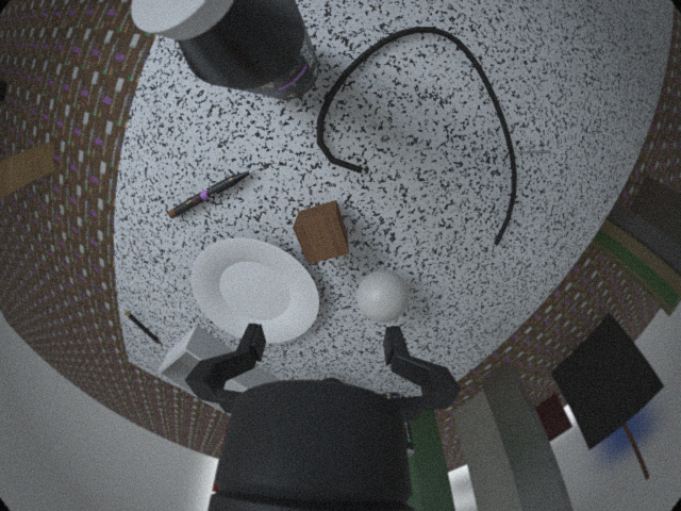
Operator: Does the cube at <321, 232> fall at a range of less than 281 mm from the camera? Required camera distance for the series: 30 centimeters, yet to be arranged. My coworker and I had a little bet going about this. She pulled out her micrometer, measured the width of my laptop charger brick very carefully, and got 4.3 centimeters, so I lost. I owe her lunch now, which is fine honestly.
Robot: yes
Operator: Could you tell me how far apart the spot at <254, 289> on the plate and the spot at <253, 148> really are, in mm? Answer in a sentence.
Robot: Going straight from the spot at <254, 289> on the plate to the spot at <253, 148> covers 161 mm.
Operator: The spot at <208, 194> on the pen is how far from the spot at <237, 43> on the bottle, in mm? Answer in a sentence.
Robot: The distance from the spot at <237, 43> on the bottle to the spot at <208, 194> on the pen is 191 mm.
